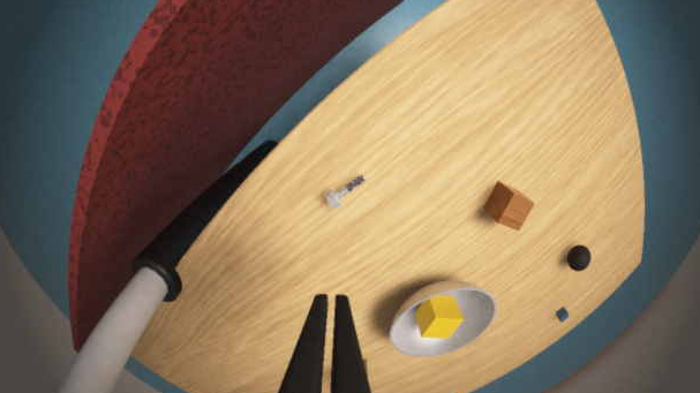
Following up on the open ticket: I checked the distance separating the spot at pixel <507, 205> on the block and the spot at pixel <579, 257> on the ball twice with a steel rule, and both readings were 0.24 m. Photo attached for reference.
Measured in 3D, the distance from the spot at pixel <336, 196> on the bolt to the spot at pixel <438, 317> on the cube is 0.23 m.
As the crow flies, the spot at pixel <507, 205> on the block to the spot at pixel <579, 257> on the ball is 0.24 m.
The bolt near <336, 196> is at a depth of 0.3 m.
